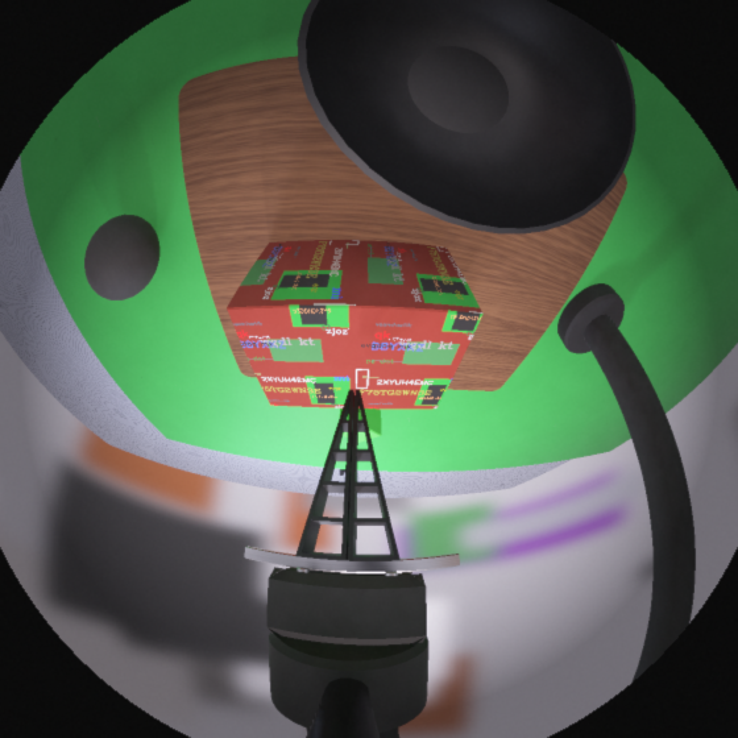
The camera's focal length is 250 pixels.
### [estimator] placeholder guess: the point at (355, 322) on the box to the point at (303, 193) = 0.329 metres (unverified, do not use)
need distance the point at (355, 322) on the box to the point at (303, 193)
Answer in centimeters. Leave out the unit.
9.8

